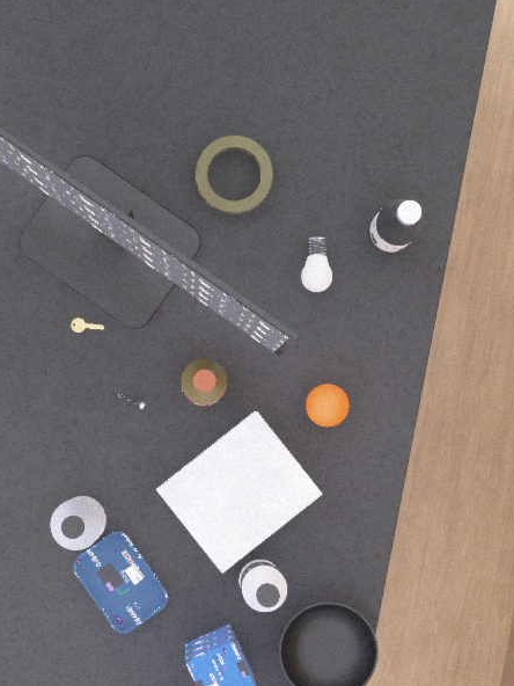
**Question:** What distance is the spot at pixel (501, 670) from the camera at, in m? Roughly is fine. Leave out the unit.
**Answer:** 3

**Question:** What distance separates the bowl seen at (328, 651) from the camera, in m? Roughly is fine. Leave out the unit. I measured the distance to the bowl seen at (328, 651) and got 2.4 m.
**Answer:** 2.4

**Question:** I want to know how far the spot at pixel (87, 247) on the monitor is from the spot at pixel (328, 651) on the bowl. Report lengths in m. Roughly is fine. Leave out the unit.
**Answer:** 0.7

